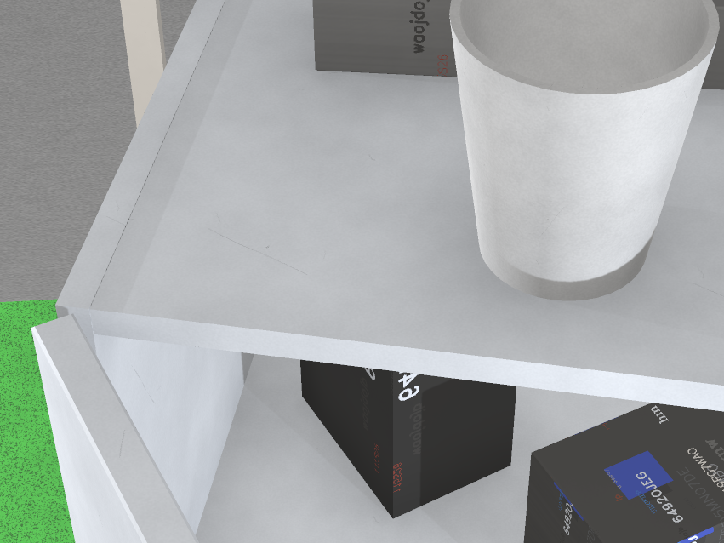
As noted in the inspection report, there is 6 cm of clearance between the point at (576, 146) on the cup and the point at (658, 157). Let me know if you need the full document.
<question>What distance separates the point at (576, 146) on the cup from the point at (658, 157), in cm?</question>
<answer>6 cm, as you mentioned.</answer>
